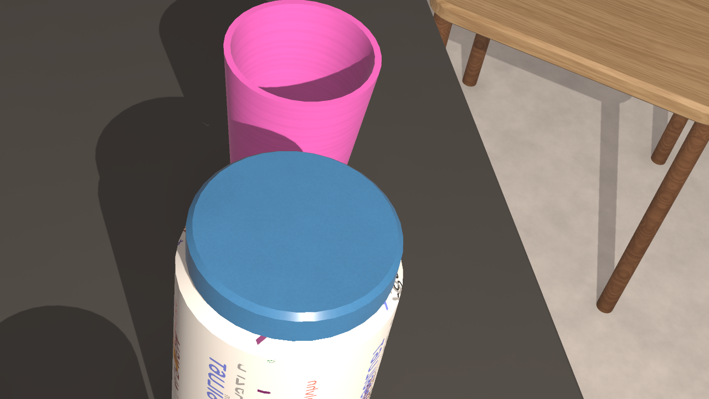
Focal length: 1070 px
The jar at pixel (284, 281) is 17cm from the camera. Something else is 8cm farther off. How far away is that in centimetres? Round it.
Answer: 25cm
